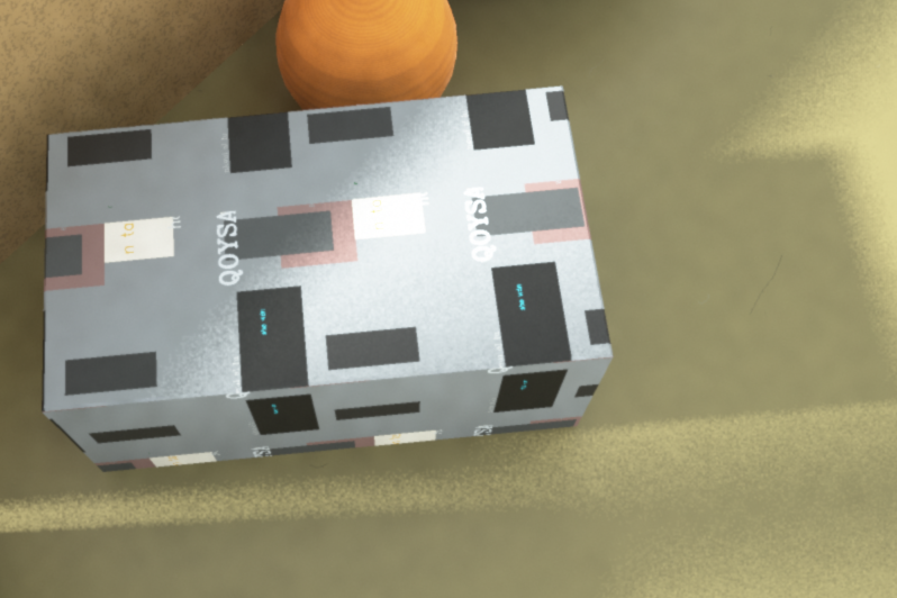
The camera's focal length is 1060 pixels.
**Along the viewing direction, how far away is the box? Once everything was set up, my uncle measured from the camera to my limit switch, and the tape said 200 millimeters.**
310 millimeters or so.

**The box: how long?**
I'd say 162 millimeters.

